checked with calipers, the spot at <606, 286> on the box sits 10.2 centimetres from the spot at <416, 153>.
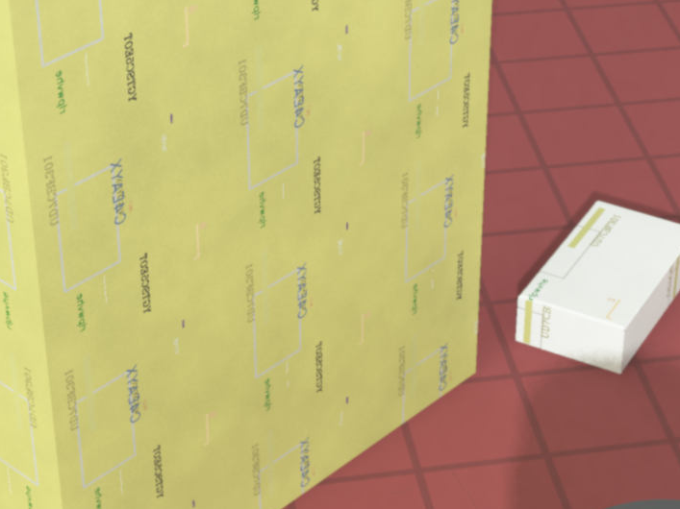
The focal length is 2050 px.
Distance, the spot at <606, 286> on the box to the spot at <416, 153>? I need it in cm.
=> 10.2 centimetres
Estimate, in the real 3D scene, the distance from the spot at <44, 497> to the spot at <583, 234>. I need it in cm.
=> 21.4 centimetres
